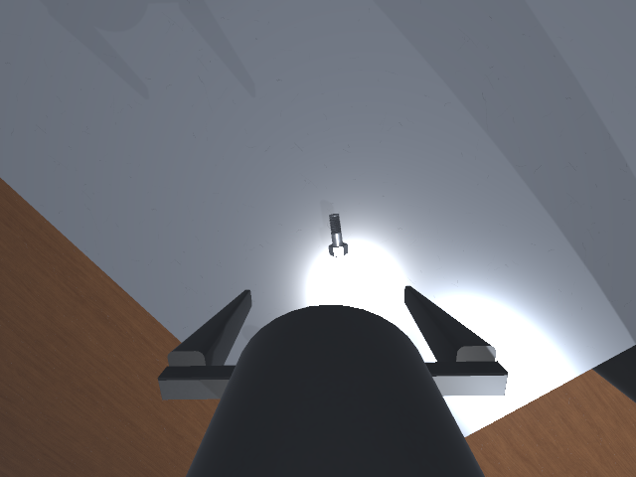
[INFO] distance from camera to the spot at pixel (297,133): 23.3 cm
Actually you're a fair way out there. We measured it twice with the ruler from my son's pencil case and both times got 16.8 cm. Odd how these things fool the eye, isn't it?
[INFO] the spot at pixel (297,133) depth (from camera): 16.8 cm
